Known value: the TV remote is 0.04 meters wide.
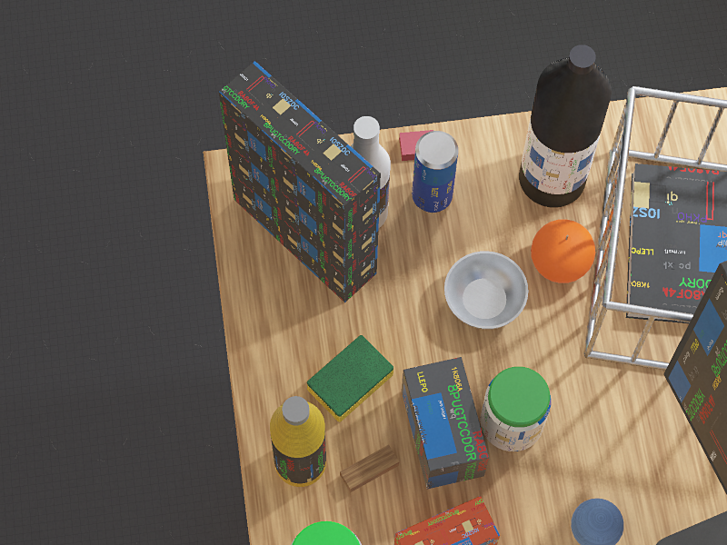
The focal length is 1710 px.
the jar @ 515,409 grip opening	0.08 meters
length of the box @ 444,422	0.14 meters
